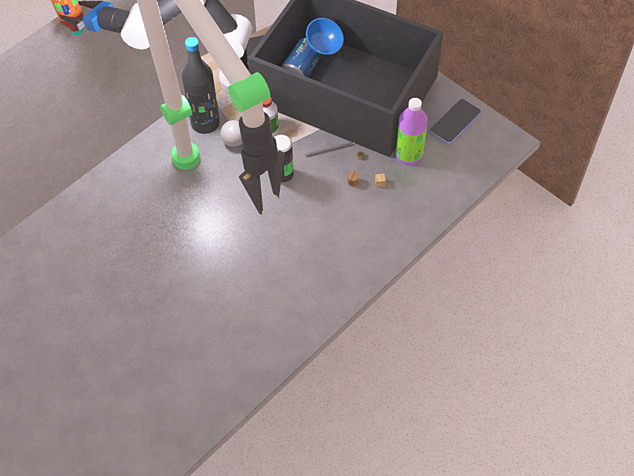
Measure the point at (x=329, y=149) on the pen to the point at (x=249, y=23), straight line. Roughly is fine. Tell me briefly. Somewhere around 0.4 m.
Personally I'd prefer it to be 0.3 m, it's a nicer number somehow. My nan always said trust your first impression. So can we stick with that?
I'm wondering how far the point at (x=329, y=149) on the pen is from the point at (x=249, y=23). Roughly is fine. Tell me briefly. Just about 0.4 m.
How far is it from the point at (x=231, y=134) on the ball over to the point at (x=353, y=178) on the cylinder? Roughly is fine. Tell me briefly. ~0.3 m
